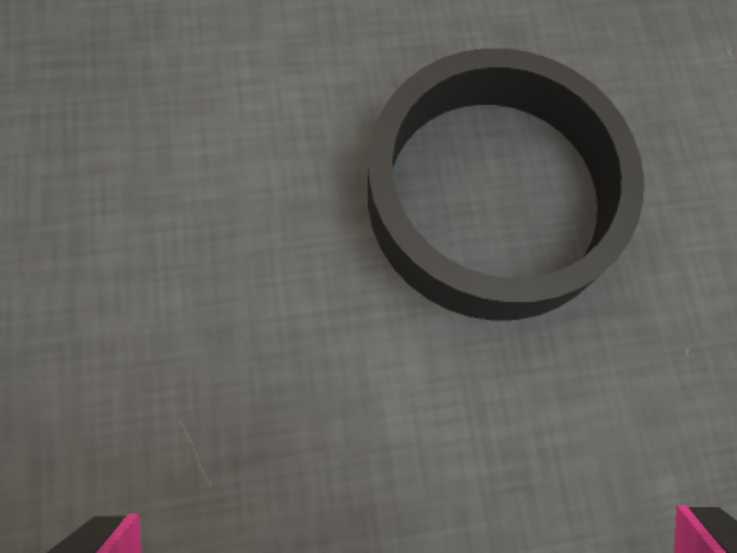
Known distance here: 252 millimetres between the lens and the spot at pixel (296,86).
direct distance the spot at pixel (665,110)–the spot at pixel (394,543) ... 187 millimetres.
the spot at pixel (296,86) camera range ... 252 millimetres.
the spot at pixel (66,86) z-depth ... 250 millimetres.
